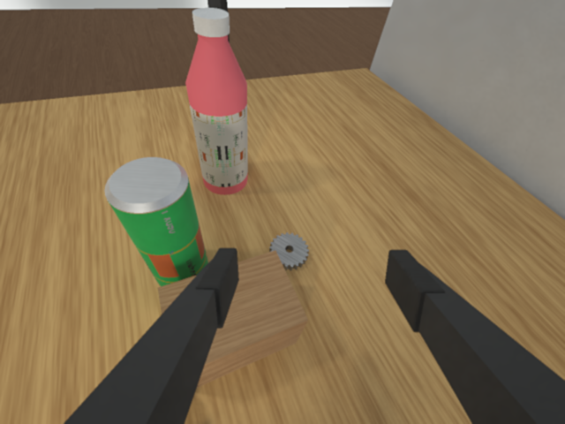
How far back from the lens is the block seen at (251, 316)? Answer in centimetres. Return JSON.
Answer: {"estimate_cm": 19.6}
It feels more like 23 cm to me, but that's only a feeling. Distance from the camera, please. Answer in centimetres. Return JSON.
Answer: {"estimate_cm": 19.6}
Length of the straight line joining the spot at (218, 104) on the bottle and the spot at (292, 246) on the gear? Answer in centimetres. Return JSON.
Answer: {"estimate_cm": 16.7}
